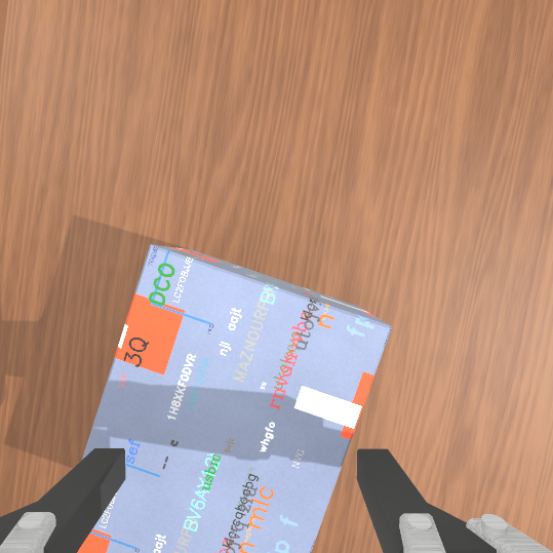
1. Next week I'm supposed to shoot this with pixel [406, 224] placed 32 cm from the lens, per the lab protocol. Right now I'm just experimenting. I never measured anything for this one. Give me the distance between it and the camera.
approx. 16.5 cm
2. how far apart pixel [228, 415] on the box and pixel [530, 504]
approx. 15 cm
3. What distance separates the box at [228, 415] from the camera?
approx. 11.7 cm
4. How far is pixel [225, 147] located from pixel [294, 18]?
approx. 6.2 cm
